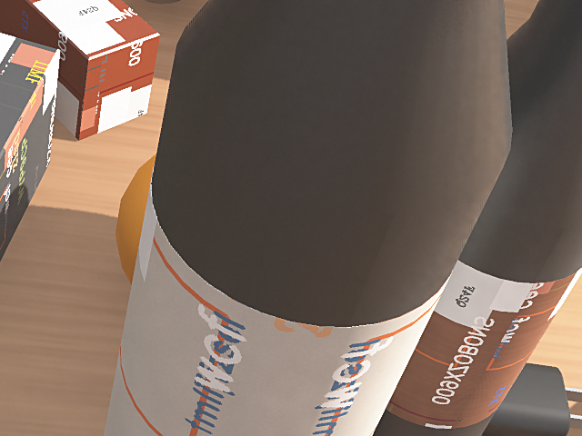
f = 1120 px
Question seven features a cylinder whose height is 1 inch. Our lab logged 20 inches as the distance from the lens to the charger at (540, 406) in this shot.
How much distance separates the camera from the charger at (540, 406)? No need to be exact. 20 inches.
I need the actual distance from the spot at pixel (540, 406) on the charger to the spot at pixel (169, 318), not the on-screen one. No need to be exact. Around 10 inches.
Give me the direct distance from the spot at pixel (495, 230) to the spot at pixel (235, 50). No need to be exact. Around 6 inches.
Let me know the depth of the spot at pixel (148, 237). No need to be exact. Around 13 inches.
